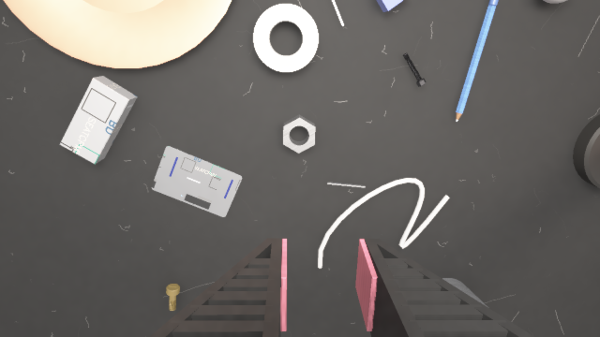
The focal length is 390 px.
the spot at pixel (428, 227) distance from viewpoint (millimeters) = 450
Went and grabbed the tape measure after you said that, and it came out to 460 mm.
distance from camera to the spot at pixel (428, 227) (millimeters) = 460
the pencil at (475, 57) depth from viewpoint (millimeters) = 394
